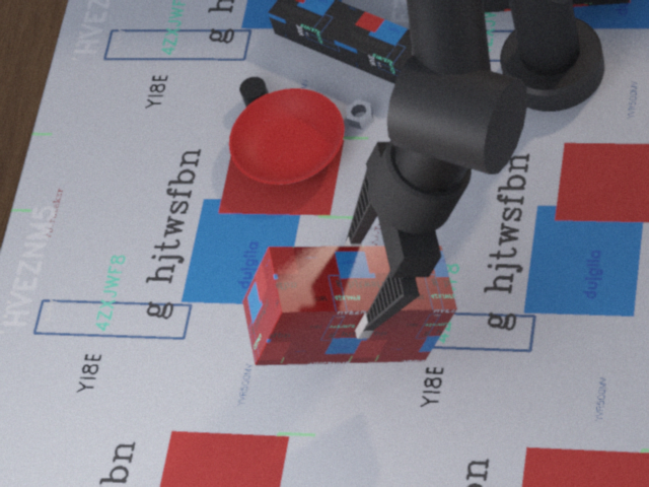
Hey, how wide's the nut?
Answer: About 0.03 m.
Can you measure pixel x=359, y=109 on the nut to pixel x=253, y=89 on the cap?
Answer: About 0.11 m.
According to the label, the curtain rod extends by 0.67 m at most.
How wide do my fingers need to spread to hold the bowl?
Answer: About 0.12 m.
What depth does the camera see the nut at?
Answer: About 2.41 m.
